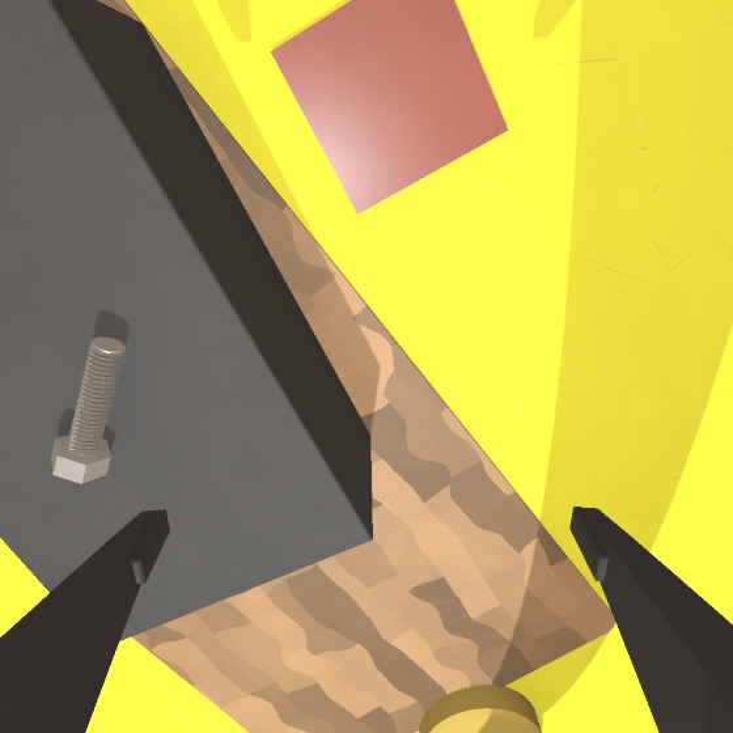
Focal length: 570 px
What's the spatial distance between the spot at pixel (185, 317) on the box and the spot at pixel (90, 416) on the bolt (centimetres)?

About 5.1 centimetres

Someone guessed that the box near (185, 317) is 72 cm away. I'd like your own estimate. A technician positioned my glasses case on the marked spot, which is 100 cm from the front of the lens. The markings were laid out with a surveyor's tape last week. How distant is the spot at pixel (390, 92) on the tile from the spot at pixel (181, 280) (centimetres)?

About 14 centimetres

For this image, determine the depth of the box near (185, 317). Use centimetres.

About 21.2 centimetres

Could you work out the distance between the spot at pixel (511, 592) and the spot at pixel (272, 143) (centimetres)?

About 31.4 centimetres

